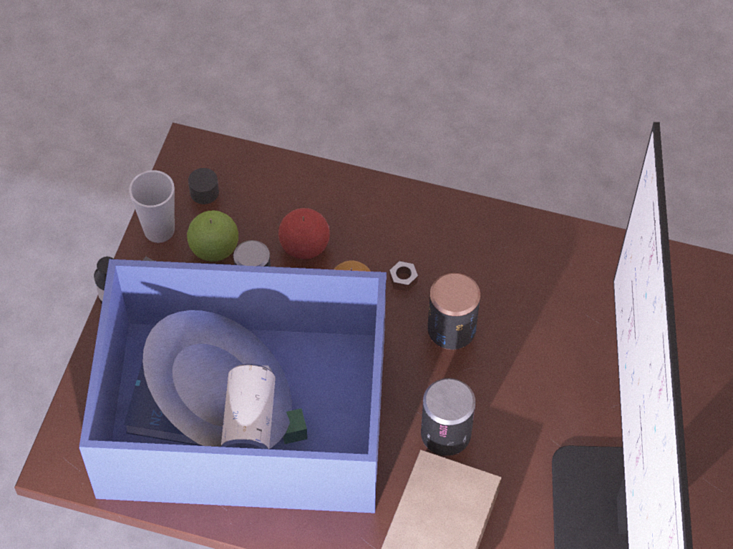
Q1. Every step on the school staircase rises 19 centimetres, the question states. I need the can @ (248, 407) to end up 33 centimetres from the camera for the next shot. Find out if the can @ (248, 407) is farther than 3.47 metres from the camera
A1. No

